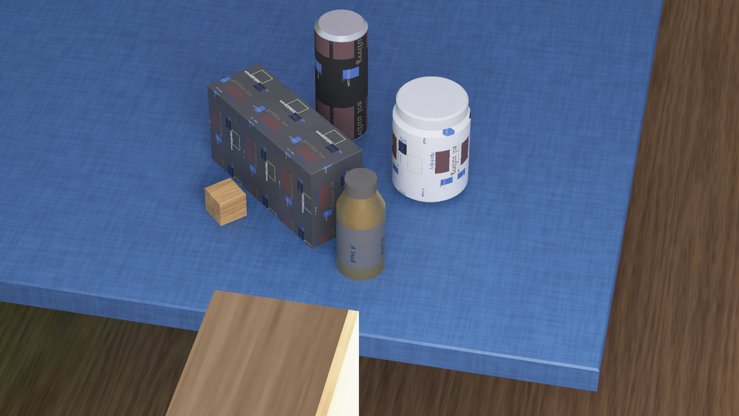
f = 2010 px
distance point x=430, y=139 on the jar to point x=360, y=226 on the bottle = 0.4 ft
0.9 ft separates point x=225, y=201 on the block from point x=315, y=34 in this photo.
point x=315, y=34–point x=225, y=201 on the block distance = 0.9 ft
